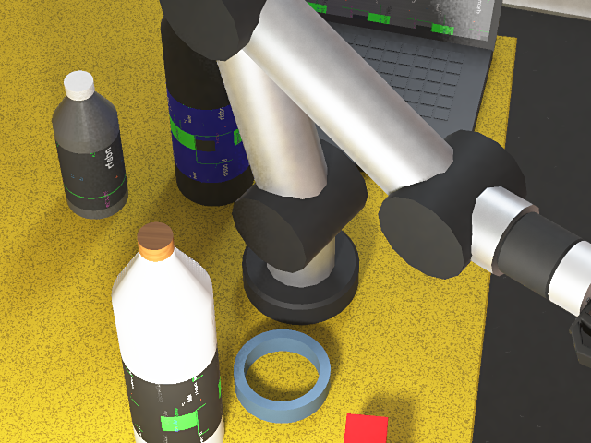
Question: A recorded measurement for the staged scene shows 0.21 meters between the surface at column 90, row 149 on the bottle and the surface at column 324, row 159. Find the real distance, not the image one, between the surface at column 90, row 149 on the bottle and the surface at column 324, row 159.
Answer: 0.21 meters

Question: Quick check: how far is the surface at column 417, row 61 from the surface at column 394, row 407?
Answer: About 0.38 meters

